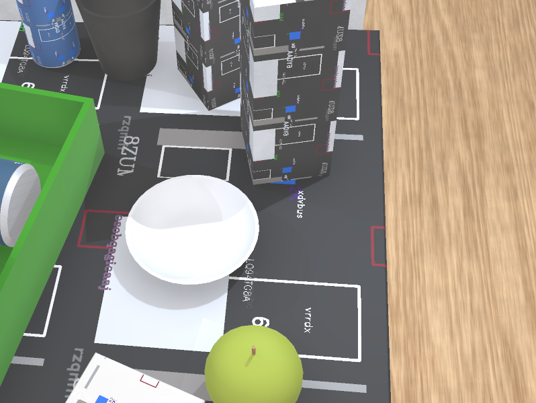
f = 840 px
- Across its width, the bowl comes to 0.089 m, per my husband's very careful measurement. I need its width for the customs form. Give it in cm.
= 8.9
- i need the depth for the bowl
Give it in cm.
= 57.5
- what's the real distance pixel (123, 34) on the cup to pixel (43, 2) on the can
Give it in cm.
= 6.6
